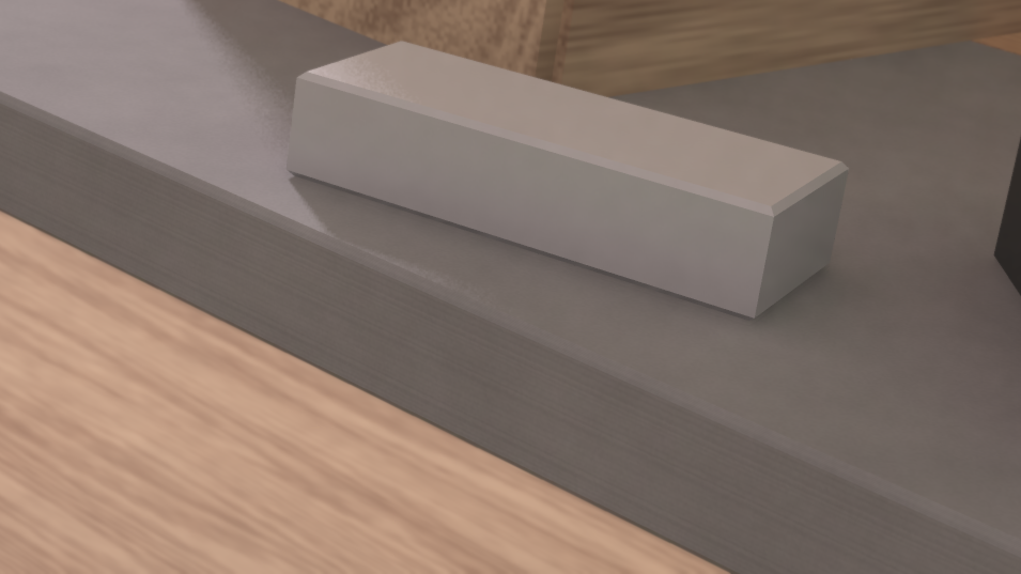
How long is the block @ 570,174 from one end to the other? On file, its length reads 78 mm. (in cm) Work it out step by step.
True span ≈ 7.8 cm (as stated)
So the length is 7.8 cm.
